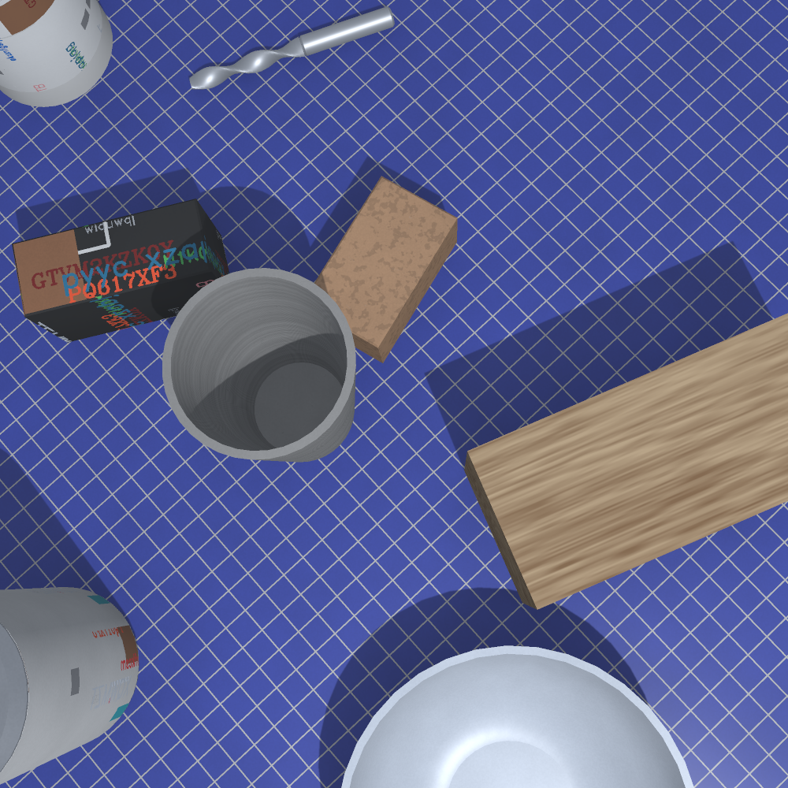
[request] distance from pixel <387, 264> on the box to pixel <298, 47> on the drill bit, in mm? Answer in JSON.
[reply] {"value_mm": 124}
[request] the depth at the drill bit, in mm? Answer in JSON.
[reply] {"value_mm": 464}
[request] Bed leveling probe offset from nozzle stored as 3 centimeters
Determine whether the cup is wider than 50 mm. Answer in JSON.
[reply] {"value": true}
